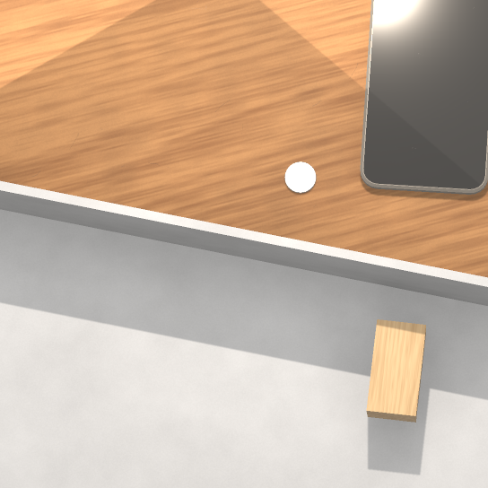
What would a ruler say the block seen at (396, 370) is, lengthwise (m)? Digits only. 0.05
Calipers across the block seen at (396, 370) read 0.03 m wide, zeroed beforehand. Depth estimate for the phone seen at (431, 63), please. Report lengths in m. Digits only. 1.77
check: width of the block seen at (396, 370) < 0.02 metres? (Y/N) N.
